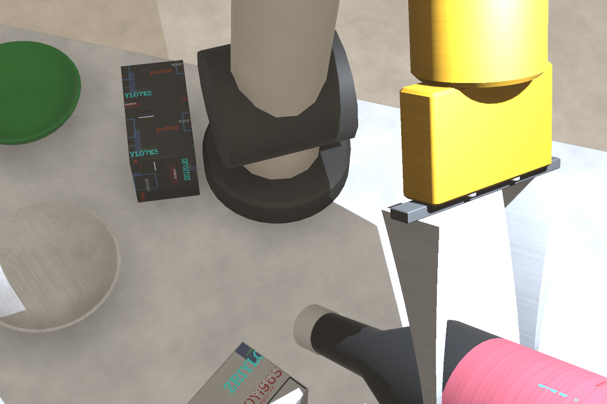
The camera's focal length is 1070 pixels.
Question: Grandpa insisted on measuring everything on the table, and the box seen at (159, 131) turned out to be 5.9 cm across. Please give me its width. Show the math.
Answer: True size = 5.9 cm (your figure)
So the width is 5.9 cm.
